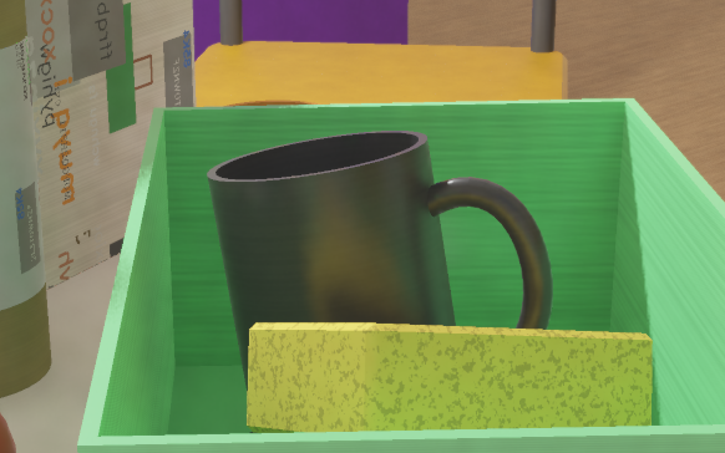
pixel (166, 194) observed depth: 0.64 m
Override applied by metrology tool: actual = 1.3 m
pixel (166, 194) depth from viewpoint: 1.3 m
